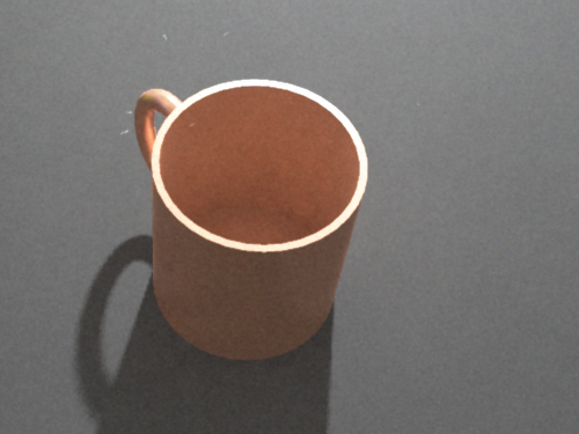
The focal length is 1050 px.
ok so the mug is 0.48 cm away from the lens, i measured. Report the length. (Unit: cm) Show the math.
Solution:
0.48 cm can't be right, so I'll go by the picture.
Distance from the camera ≈ 48.3 cm
Endpoints: (244, 81), (271, 357)
Apparent size = √((271 − 244)² + (357 − 81)²) = 277 px
Physical size = distance from the camera × apparent size / focal length = 48.3 × 277 / 1050 = 12.7 cm
